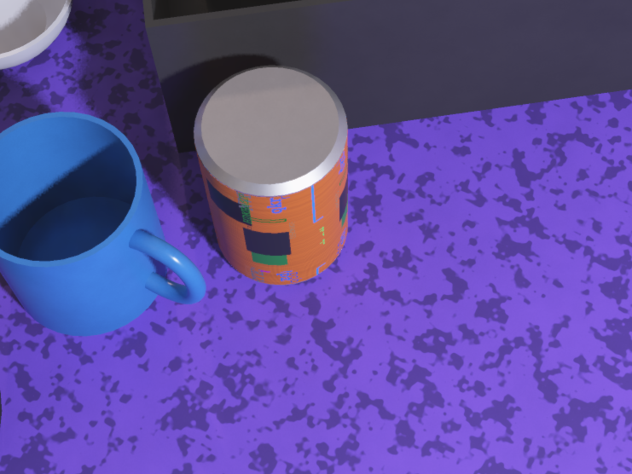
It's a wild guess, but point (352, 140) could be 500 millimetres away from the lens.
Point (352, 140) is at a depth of 665 millimetres.
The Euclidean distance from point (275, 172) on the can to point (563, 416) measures 200 millimetres.
